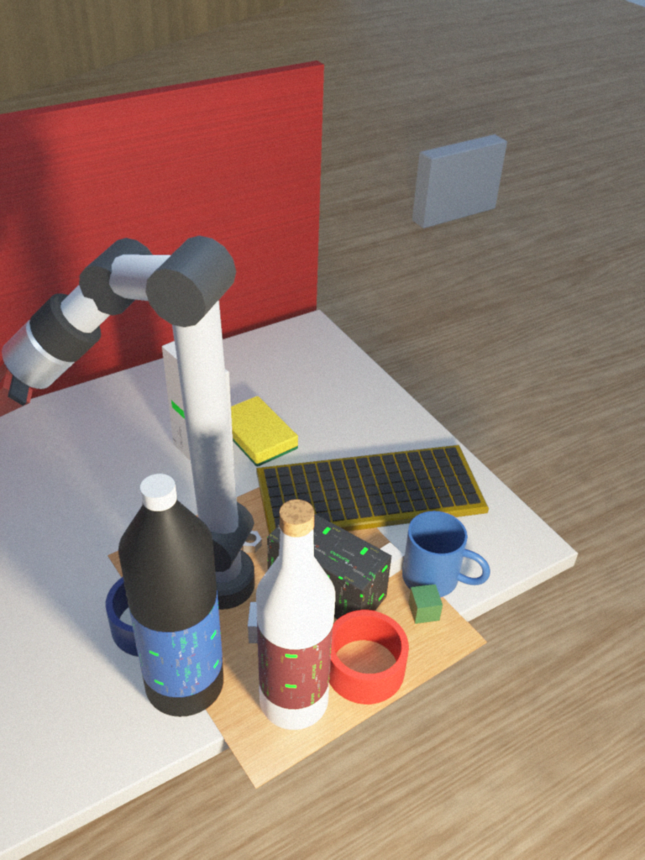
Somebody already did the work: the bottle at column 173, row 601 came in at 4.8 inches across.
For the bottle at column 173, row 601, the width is 4.8 inches.
